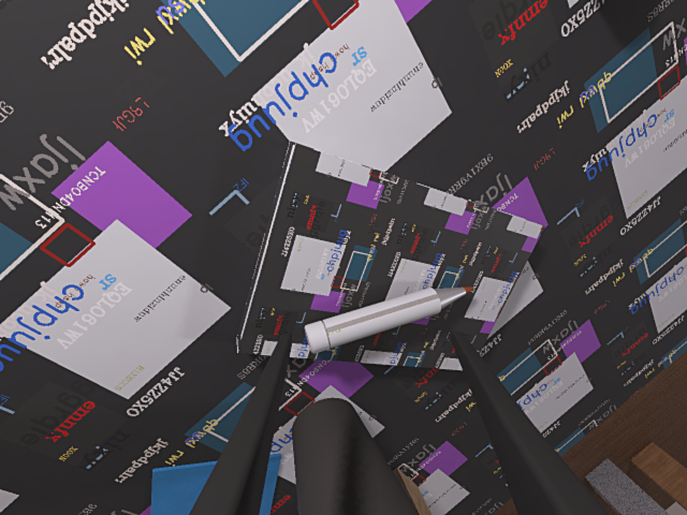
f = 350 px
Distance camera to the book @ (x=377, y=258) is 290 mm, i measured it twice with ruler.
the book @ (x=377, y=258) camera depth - 290 mm
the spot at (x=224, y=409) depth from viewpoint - 329 mm
